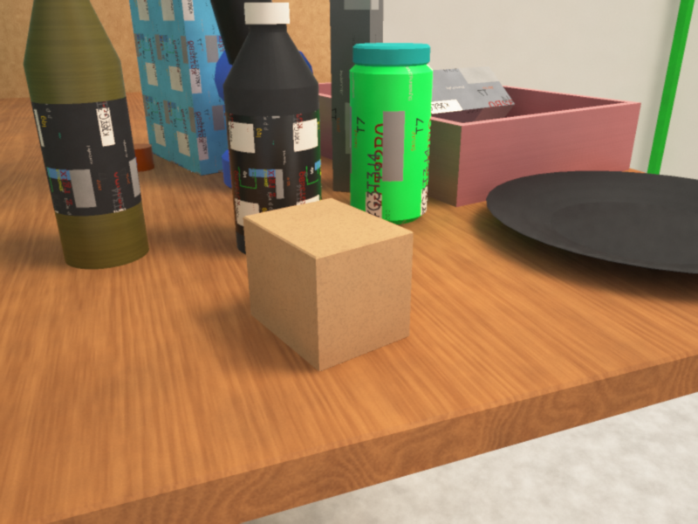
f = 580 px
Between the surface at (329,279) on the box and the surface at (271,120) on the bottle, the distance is 6.3 inches.
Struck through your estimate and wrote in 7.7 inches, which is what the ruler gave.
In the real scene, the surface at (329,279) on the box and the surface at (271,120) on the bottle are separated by 7.7 inches, point to point.
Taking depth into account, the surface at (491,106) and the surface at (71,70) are 24.8 inches apart.
